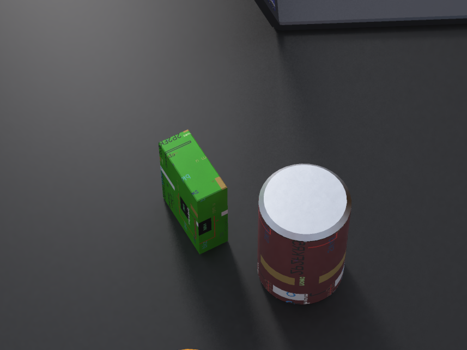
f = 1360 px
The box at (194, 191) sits 111 cm from the camera.
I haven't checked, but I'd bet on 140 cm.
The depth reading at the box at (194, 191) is 111 cm.
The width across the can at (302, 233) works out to 7 cm.
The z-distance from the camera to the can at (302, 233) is 106 cm.
